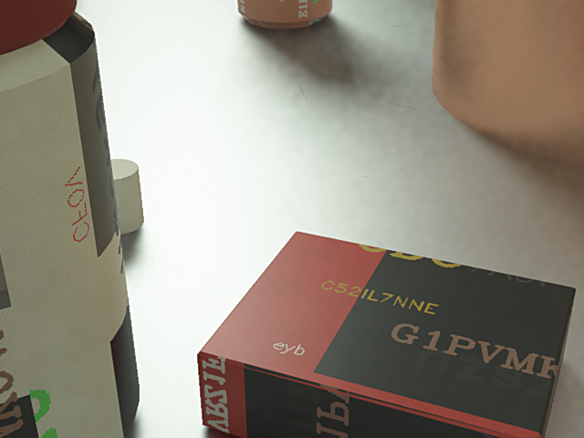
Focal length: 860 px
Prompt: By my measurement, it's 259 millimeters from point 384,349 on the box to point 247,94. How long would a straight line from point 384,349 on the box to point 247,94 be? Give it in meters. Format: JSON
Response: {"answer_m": 0.259}

